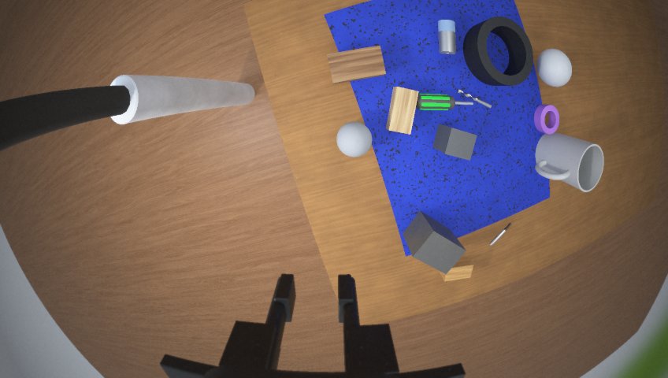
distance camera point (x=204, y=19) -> 0.89 m.
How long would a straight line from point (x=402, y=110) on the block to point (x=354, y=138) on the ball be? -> 0.083 m.
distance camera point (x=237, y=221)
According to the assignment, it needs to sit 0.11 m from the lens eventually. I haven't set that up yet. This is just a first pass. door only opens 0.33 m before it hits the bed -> 1.203 m.
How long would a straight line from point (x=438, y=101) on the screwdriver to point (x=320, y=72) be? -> 0.176 m.
